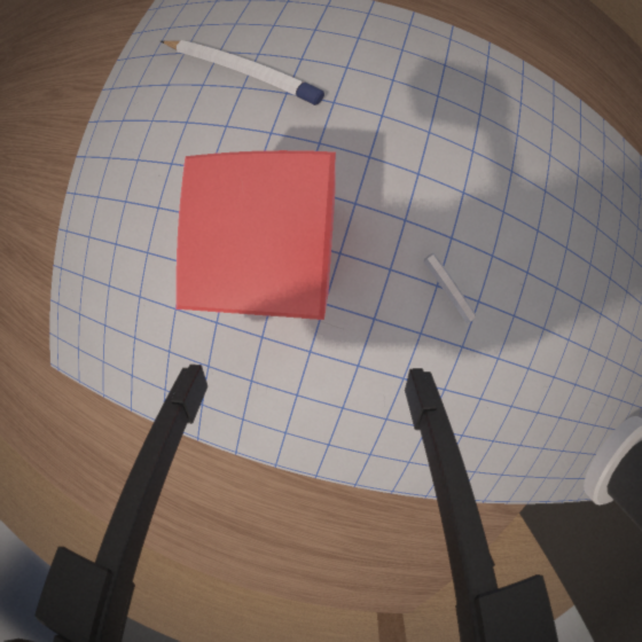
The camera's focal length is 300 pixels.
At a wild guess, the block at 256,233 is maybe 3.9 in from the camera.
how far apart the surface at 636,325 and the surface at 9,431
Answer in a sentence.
I get 24.3 in.

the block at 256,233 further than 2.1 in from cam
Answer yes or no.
yes

